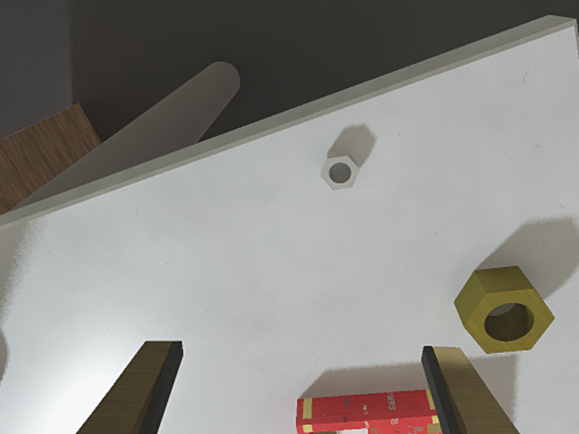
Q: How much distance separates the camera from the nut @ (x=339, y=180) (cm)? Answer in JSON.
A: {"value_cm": 21.9}
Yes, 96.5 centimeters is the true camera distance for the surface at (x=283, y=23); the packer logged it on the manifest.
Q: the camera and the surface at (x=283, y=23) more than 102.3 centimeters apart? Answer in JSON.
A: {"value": false}
